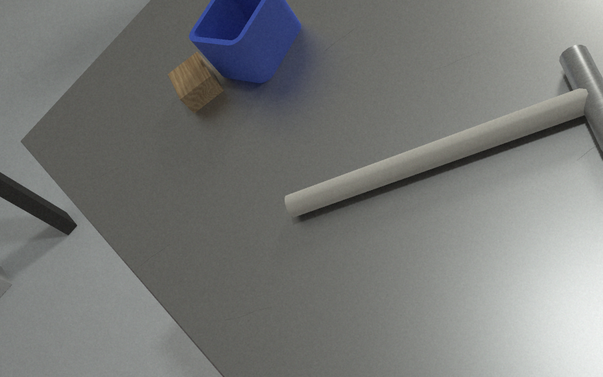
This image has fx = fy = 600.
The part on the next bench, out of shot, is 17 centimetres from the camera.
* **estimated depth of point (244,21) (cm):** 84
